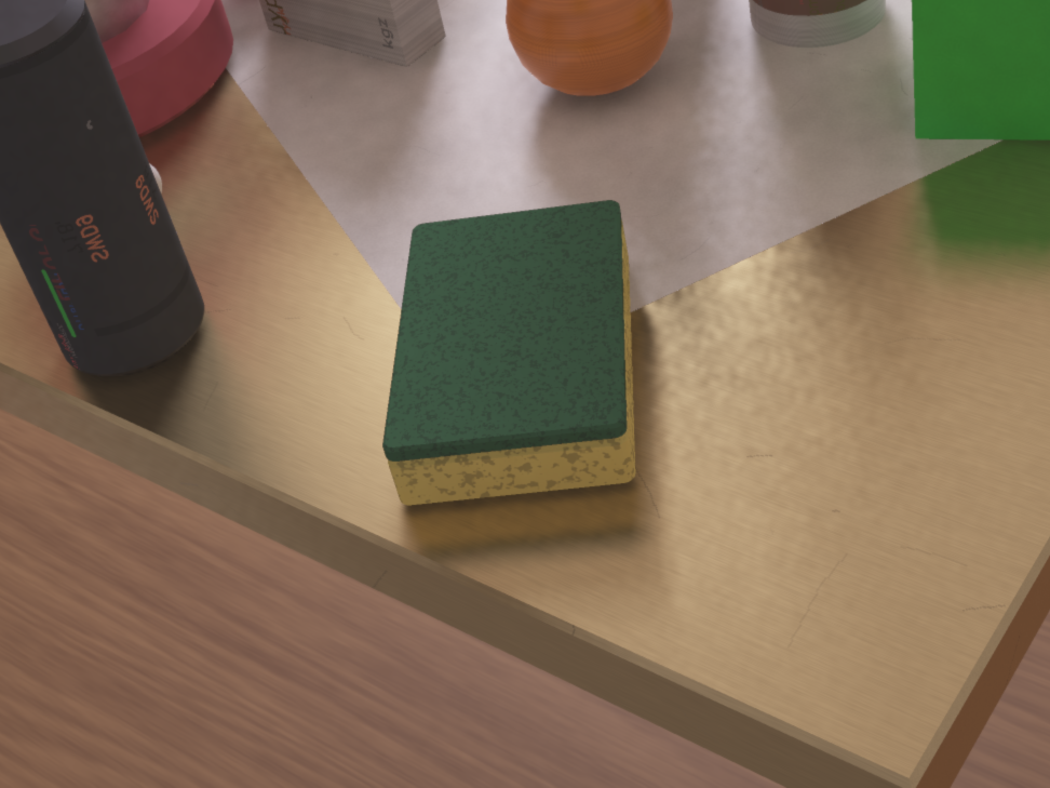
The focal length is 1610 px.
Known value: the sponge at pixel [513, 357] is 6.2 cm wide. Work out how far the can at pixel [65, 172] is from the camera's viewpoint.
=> 42.2 cm
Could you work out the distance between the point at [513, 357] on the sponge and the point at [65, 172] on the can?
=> 12.8 cm
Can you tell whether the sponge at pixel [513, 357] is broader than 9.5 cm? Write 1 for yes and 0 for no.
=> 0
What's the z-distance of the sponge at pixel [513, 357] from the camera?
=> 41.4 cm
